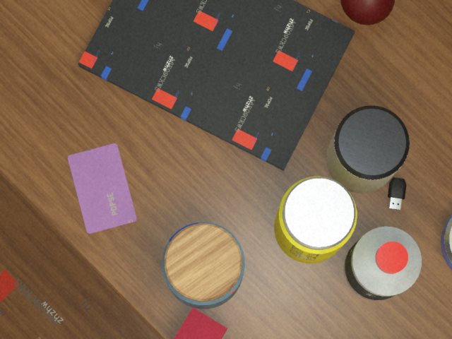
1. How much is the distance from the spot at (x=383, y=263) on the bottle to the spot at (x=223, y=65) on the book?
~30 centimeters
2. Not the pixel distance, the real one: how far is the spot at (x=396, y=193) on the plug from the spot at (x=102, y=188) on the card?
~31 centimeters
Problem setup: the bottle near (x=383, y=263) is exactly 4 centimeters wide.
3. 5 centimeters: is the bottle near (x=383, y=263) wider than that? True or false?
False
